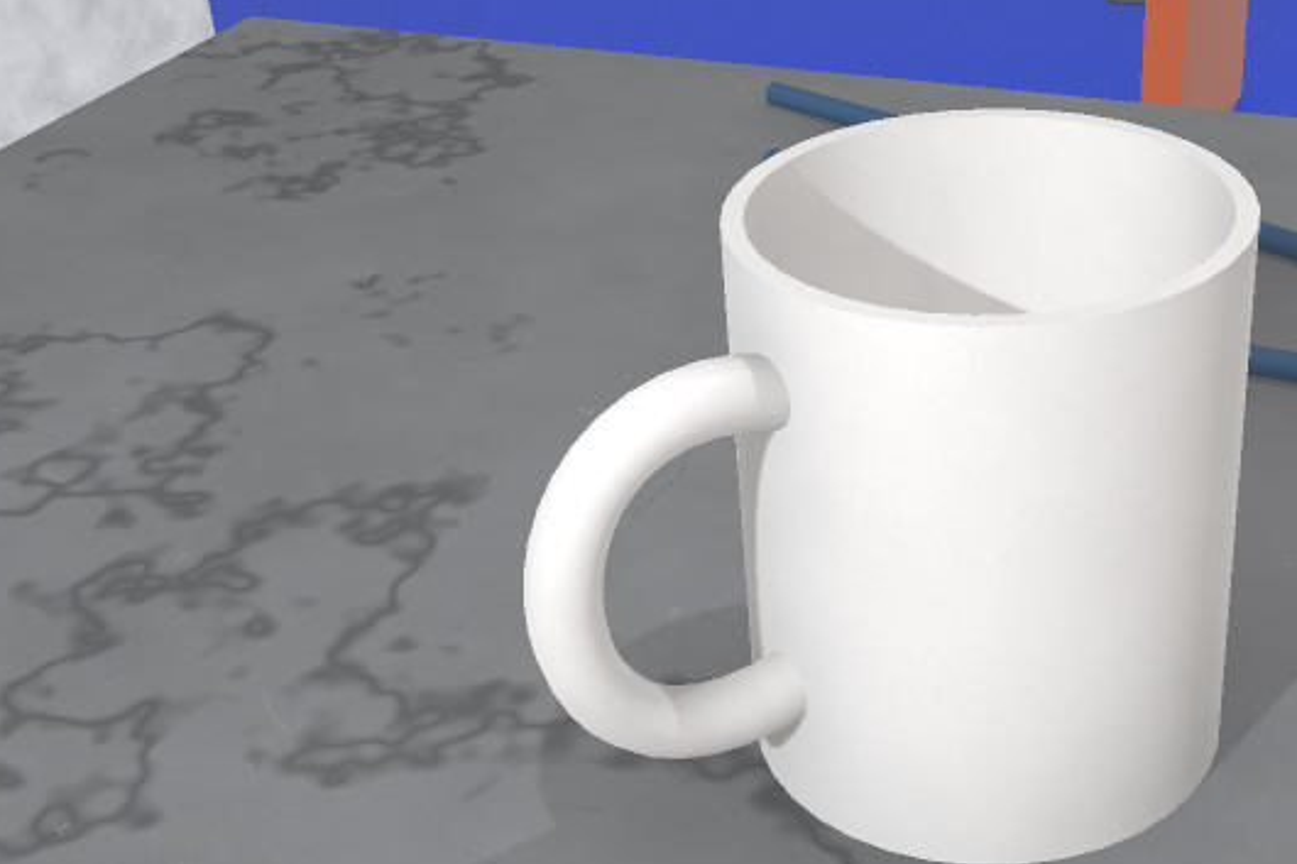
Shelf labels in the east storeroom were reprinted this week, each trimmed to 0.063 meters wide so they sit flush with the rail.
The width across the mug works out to 0.089 meters.
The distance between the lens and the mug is 0.25 meters.
